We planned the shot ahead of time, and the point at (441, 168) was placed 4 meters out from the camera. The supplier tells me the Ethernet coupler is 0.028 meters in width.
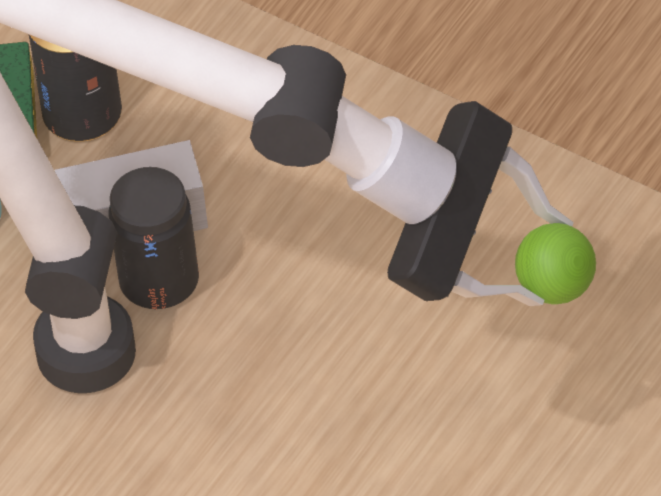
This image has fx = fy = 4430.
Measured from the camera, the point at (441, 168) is 4 meters away.
